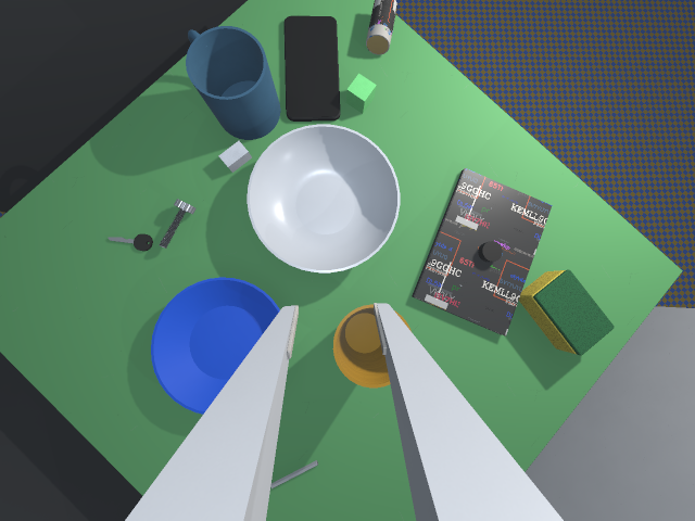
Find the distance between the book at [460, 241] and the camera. ~15.3 inches.
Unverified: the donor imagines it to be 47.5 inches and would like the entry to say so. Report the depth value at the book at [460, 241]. ~15.3 inches.
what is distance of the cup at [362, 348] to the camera ~14.8 inches.
